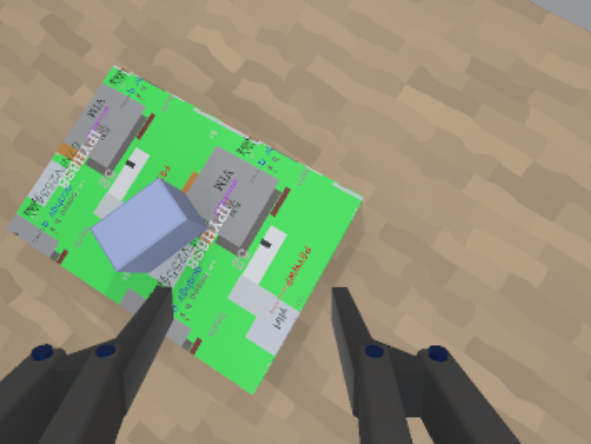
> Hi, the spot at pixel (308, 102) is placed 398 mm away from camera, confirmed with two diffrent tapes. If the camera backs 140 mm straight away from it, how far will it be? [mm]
538 mm
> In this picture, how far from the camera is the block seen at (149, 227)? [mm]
300 mm
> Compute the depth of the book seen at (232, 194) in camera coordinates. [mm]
359 mm
